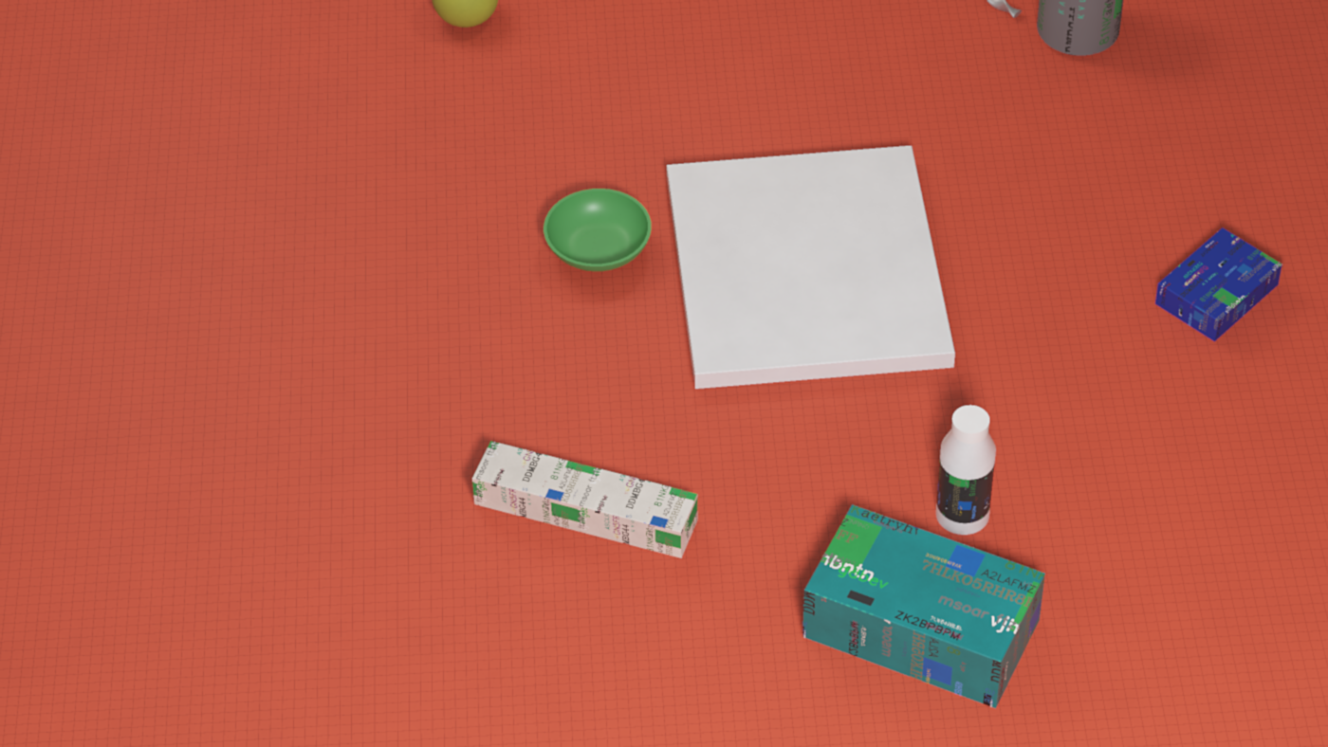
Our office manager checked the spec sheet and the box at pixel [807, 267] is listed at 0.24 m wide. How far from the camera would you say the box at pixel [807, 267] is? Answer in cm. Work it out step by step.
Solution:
True span = 24.0 cm, as given
Opposite edges: (681, 276), (933, 256)
Span in the image = √((933 − 681)² + (276 − 256)²) = 253 px
Focal length ≈ 3130 px
Depth = focal length × true span / span in the image = 3130 × 24.0 / 253 = 296.9 cm
